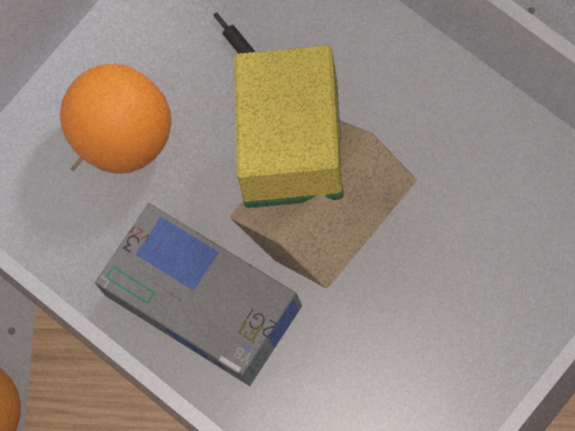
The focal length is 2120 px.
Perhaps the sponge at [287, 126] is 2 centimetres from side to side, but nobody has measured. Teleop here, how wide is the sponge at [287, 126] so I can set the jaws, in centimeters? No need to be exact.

6

